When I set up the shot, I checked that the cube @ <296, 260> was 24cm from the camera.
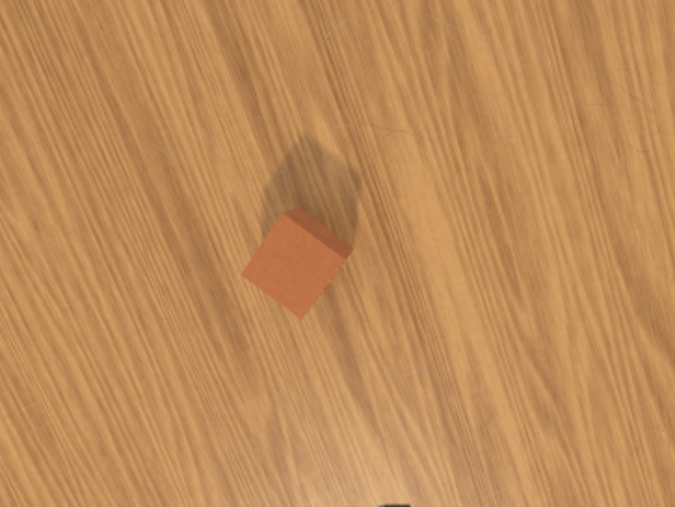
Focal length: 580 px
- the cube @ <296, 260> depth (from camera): 24cm
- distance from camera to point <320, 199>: 26.8cm
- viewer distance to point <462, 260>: 26.3cm
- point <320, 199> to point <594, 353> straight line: 14.3cm
